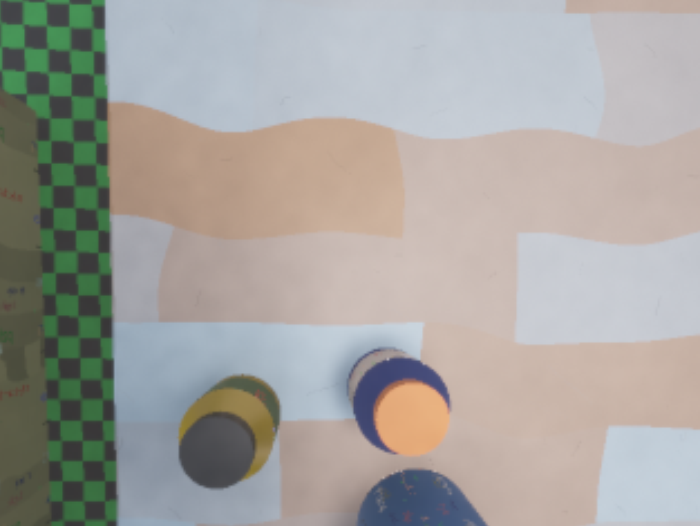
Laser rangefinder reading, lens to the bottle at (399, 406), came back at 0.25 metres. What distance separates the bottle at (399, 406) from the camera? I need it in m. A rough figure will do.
That's given as 0.25 metres.

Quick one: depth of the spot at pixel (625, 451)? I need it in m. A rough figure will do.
0.35 metres.

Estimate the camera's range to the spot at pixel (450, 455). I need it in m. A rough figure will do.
0.35 metres from the camera.

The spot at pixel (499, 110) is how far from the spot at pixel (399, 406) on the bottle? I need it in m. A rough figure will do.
0.18 metres

